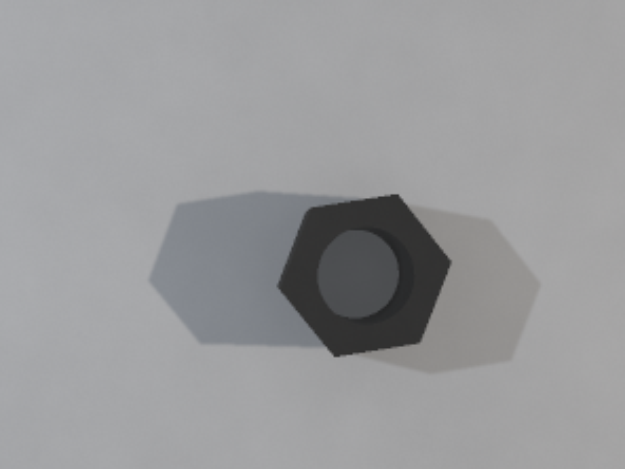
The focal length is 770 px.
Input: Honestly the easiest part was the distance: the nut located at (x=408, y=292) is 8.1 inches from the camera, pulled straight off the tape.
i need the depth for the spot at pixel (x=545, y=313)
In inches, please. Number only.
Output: 8.9
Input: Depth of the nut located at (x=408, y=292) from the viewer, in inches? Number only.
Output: 8.1
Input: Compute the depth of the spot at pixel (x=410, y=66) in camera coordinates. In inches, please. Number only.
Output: 8.9
